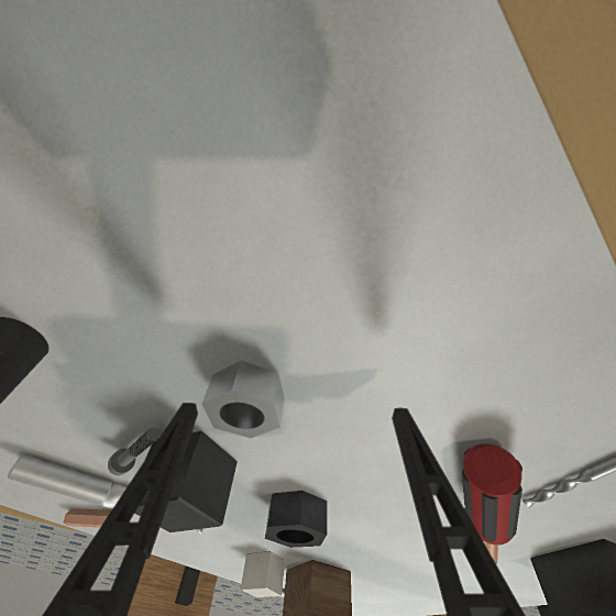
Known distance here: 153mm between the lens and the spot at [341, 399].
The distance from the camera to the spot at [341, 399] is 153mm.
